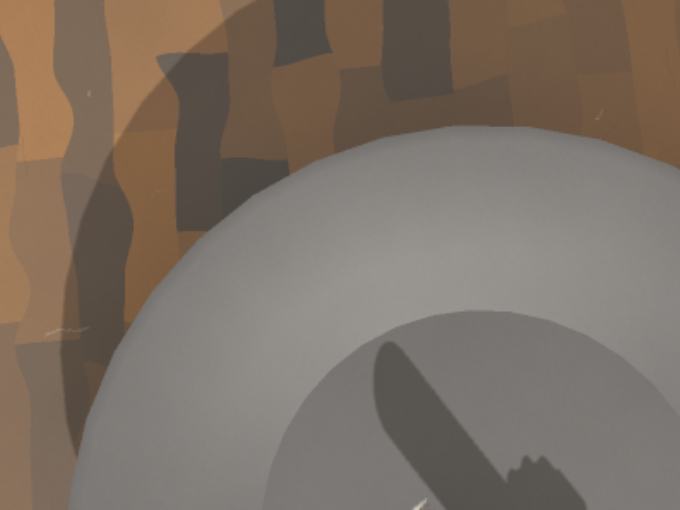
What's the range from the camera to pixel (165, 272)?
Approximately 26.3 centimetres.
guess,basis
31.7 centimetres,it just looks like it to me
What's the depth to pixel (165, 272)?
Approximately 26.3 centimetres.
